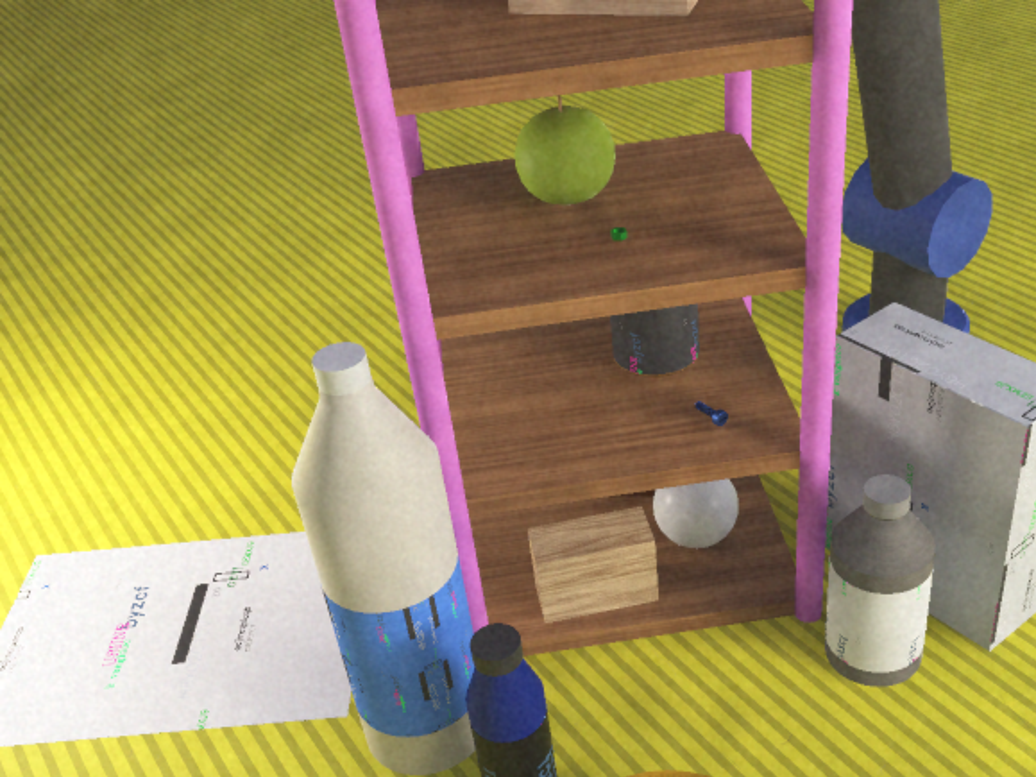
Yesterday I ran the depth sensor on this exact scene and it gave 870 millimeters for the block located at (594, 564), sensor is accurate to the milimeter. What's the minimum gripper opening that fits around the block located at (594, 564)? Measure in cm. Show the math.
Distance ~ 87.0 cm (as stated)
Edges: (535, 575), (653, 552)
Span in pixels = sqrt((653 - 535)**2 + (575 - 552)**2) = 120 px
Focal length ~ 1190 px
True span = distance * span in pixels / focal length = 87.0 * 120 / 1190 = 8.8 cm
